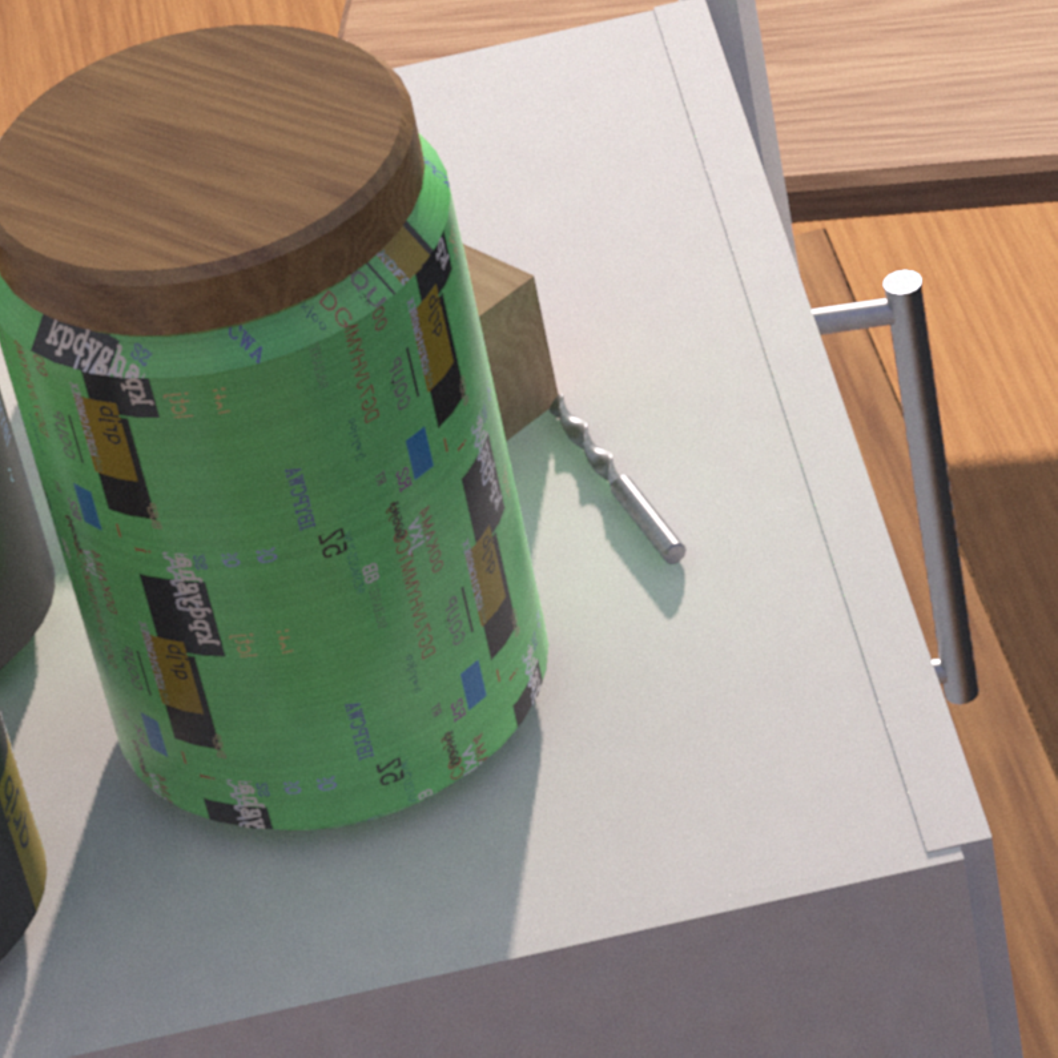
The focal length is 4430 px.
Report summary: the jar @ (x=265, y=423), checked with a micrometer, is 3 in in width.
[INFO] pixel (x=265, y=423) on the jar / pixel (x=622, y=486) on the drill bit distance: 5 in
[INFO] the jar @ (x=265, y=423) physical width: 3 in
